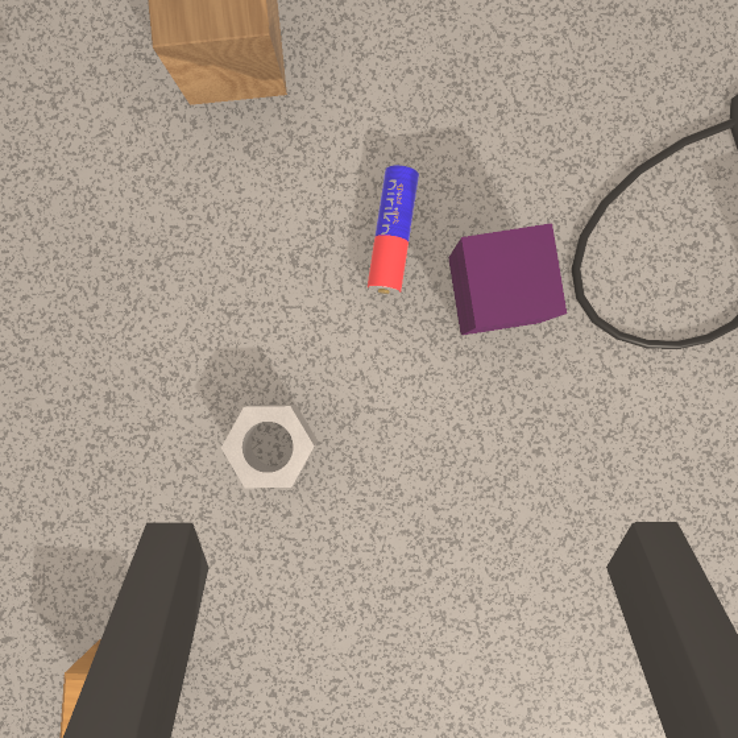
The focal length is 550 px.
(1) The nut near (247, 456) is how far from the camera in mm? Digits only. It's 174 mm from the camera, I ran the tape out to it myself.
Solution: 174
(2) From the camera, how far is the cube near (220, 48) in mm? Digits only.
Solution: 157
